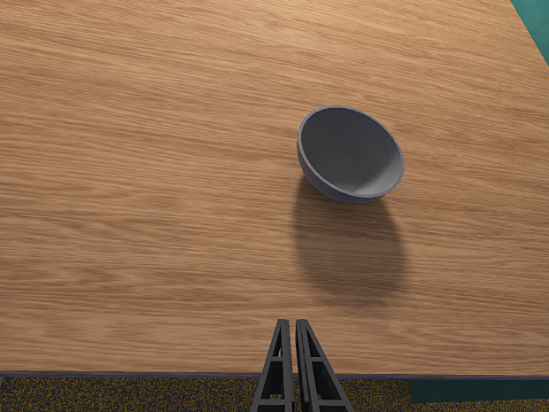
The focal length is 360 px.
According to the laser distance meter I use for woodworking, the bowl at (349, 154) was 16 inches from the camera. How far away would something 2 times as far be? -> That would be 32 inches.
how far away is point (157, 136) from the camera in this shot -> The depth is 14 inches.
